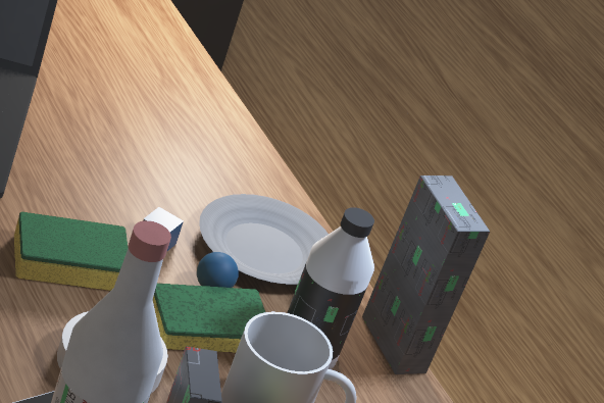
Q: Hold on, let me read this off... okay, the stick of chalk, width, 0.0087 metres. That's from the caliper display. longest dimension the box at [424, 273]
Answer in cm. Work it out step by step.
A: Distance: about 180.8 cm
Edge pixels: (388, 362), (461, 189)
Apparent size = sqrt((461 - 388)^2 + (362 - 189)^2) = 188 px
Focal length: about 1810 px
Actual size = distance * apparent size / focal length = 180.8 * 188 / 1810 = 18.8 cm
